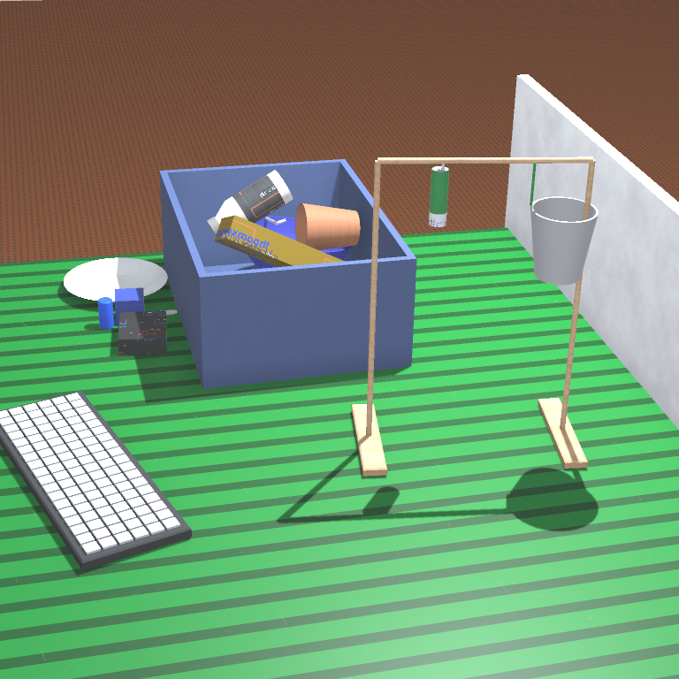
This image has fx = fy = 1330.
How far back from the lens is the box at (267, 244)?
About 1.88 metres
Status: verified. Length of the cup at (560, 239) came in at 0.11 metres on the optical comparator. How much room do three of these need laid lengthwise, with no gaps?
0.33 metres
